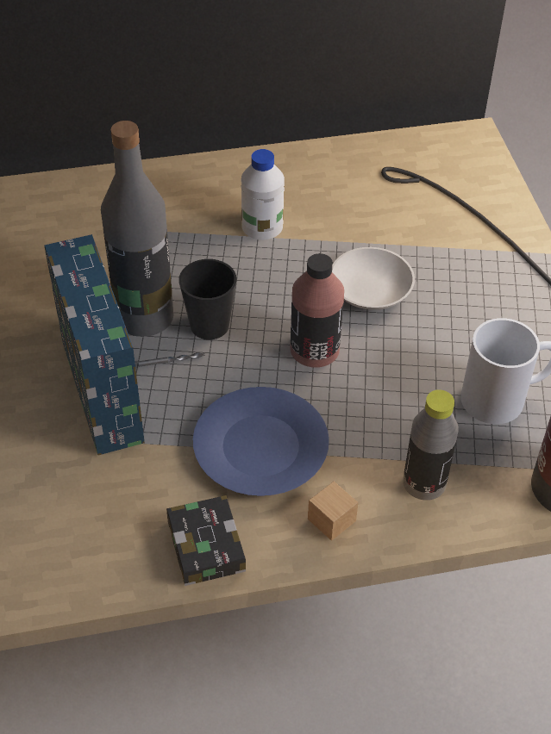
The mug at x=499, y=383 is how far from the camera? I'd say 1.35 metres.
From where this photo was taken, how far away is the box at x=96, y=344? 1.25 metres from the camera.
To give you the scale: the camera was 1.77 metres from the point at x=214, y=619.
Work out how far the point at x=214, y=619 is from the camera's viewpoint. The stated value is 1.77 metres.
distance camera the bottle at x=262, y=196 The depth is 1.43 metres.
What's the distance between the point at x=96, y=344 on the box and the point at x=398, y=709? I get 0.82 metres.
